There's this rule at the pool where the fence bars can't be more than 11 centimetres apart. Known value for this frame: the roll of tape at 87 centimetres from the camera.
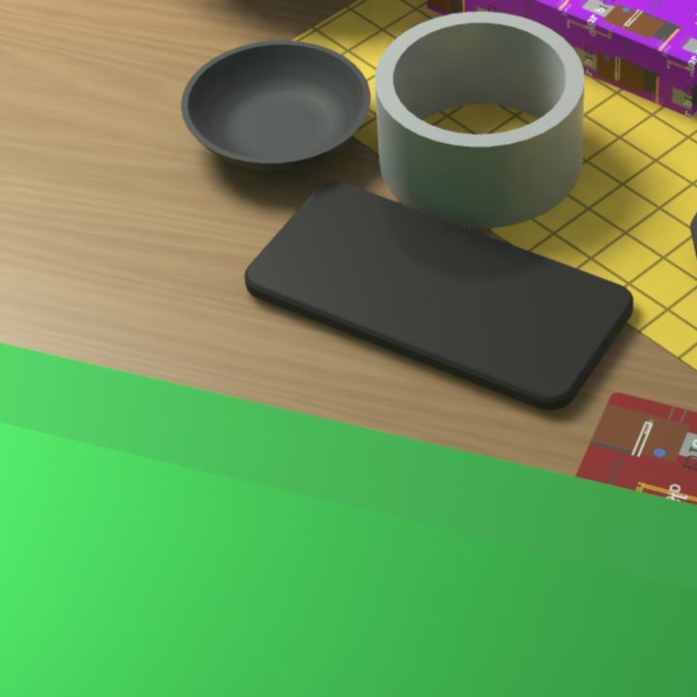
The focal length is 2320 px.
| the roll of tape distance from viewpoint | 87 centimetres |
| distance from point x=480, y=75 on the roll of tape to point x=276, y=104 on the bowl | 7.8 centimetres |
